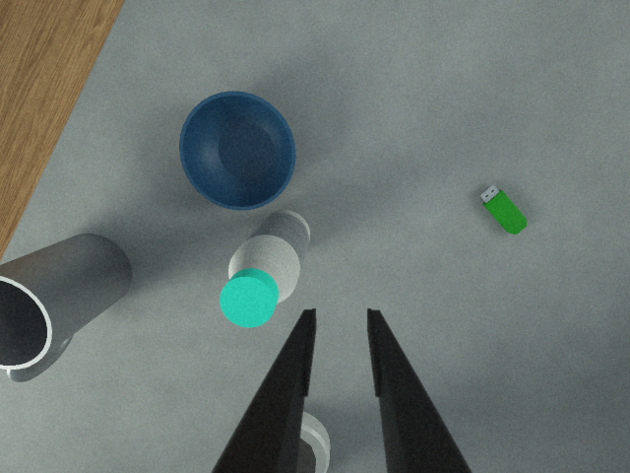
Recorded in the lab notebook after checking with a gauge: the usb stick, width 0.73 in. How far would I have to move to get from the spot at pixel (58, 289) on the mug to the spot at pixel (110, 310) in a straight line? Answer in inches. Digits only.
4.1

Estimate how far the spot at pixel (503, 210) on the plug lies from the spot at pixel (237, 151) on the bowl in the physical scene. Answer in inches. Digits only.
9.1

